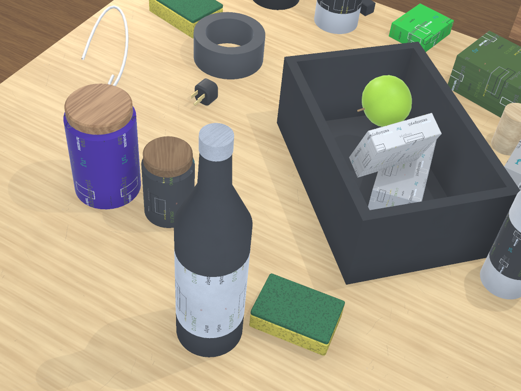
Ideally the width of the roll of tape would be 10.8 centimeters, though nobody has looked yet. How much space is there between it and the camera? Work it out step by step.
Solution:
Physical span ≈ 10.8 cm
Edge pixels: (194, 44), (264, 46)
Span in the image = sqrt((264 - 194)^2 + (46 - 44)^2) = 70 px
Focal length ≈ 740 px
Depth = focal length * physical span / span in the image = 740 * 10.8 / 70 = 114.2 cm
